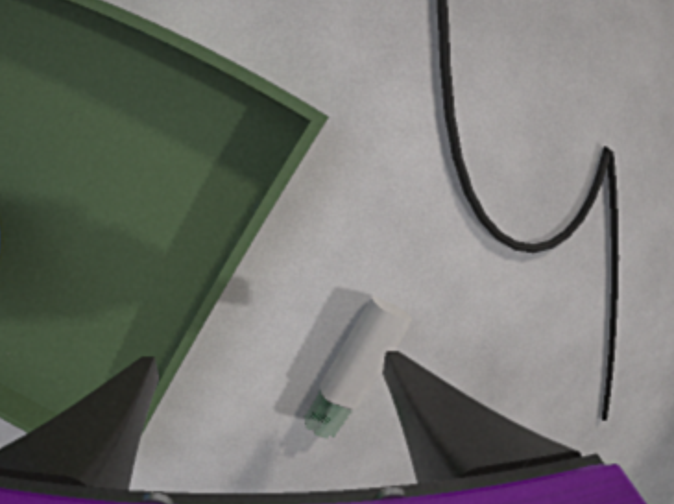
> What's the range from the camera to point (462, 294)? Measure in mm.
152 mm
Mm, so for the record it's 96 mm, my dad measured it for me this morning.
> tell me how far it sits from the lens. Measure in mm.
96 mm
